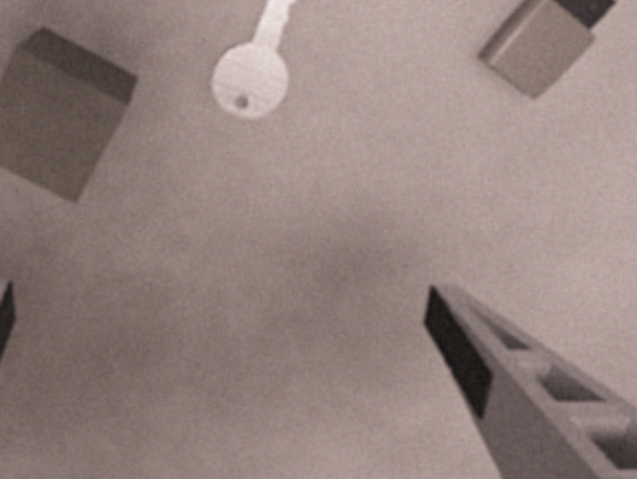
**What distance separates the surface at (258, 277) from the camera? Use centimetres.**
~20.4 cm.

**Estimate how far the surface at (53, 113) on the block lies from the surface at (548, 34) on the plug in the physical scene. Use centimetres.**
~12.4 cm.

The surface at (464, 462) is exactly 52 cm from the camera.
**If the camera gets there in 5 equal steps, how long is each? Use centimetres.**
10.4 cm.

